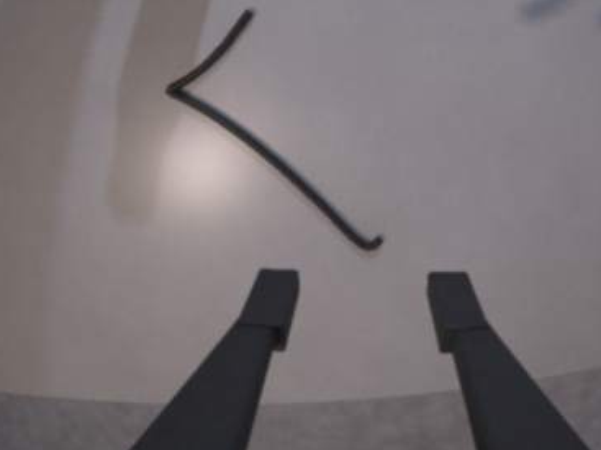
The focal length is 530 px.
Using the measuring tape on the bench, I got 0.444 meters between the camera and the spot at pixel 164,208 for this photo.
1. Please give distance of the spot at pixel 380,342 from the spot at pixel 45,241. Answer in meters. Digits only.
0.332
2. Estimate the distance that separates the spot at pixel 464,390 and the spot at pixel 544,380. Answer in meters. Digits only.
1.598
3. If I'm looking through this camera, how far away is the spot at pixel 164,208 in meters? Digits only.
0.444
